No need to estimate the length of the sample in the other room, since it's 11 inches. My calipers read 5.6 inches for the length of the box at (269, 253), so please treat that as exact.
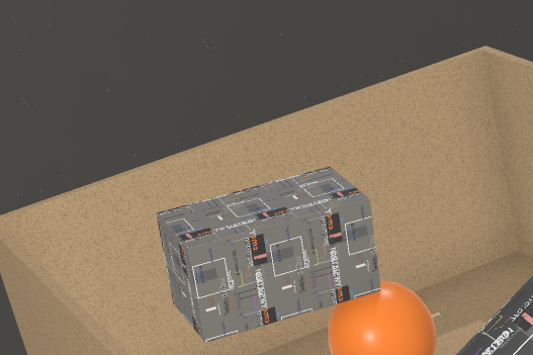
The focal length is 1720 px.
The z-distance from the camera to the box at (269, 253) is 44.4 inches.
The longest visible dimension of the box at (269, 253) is 5.6 inches.
